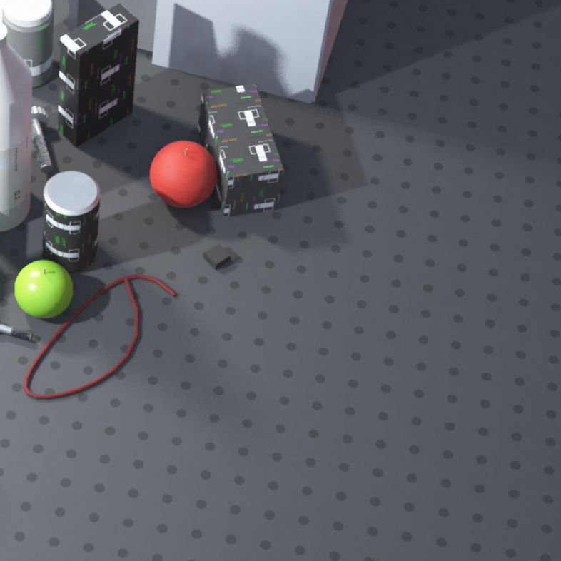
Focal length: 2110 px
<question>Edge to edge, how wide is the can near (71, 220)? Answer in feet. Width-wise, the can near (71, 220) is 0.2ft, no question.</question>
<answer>0.2ft</answer>
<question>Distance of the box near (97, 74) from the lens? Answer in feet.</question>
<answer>Approximately 8ft</answer>
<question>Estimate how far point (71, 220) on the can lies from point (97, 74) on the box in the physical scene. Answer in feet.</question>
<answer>Approximately 0.7ft</answer>
